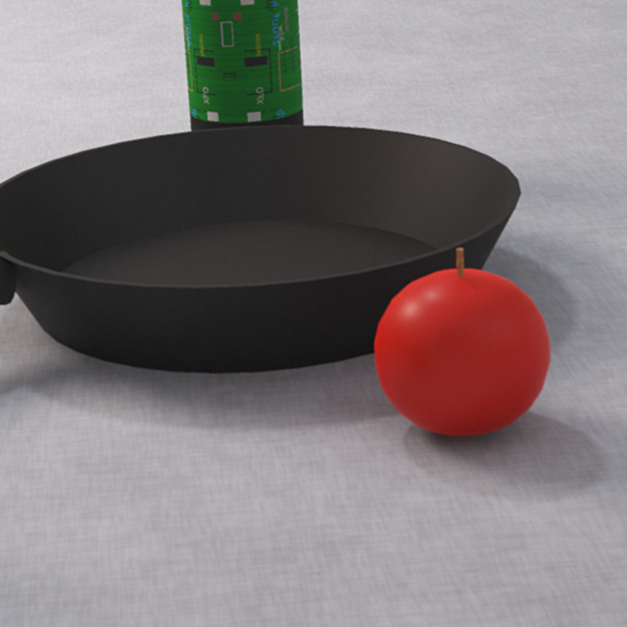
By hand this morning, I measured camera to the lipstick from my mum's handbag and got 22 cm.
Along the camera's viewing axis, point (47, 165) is 88.8 cm out.
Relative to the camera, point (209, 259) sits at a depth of 87.4 cm.
